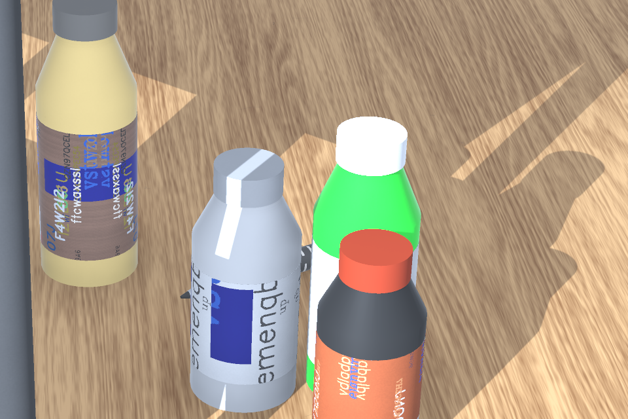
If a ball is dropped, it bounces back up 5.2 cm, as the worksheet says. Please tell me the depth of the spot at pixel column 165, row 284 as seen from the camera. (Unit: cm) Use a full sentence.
Measured from the camera, the spot at pixel column 165, row 284 is 94.3 centimeters away.
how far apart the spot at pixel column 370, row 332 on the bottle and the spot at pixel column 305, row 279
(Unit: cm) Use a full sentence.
As the crow flies, the spot at pixel column 370, row 332 on the bottle to the spot at pixel column 305, row 279 is 17.5 centimeters.
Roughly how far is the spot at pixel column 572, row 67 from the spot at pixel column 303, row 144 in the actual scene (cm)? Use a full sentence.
Measured in 3D, the distance from the spot at pixel column 572, row 67 to the spot at pixel column 303, row 144 is 20.2 centimeters.
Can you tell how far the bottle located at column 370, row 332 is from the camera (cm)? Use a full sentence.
The camera sees the bottle located at column 370, row 332 at a depth of 78.1 centimeters.
